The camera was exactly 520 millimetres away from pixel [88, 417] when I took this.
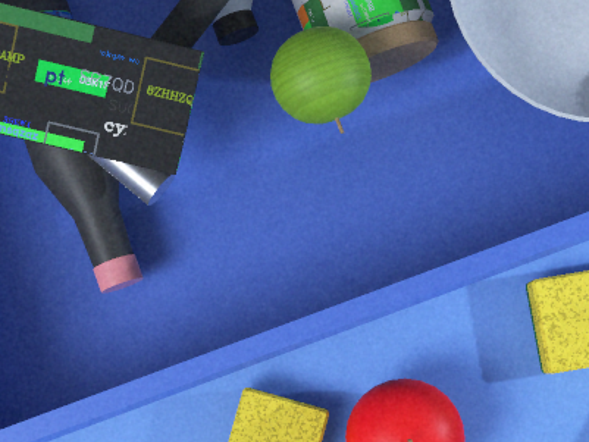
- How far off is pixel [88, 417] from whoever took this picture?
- That's 520 millimetres.
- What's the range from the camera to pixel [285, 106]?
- Depth: 548 millimetres.
